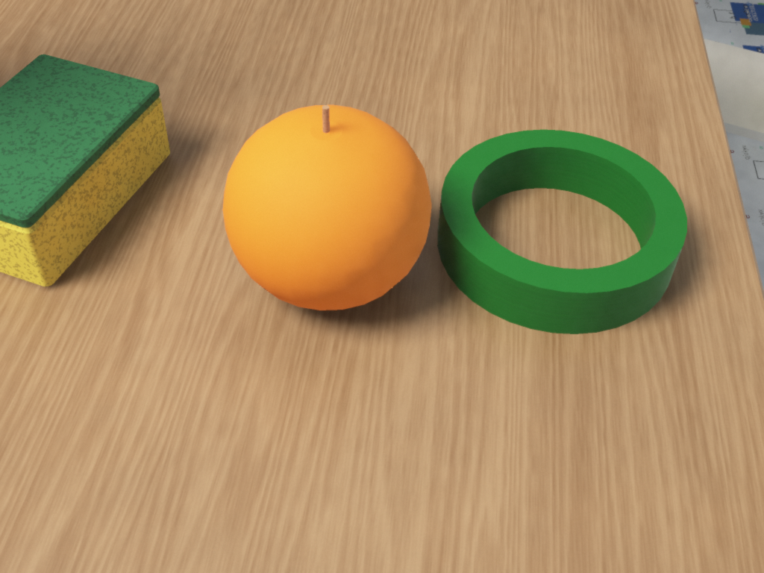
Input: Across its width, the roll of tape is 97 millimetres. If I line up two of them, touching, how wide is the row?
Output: 194 millimetres
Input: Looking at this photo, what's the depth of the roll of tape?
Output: 345 millimetres
